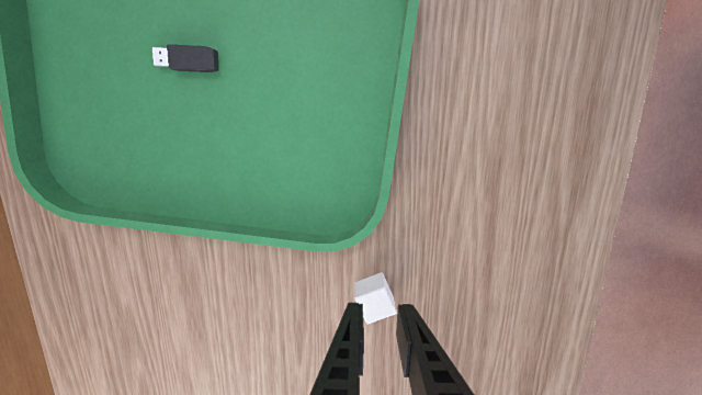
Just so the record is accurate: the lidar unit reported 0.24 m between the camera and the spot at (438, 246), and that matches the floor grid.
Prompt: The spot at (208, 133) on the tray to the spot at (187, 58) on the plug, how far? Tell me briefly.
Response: It comes to 0.053 m.

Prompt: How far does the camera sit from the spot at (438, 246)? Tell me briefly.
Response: No need to estimate: it's 0.24 m.

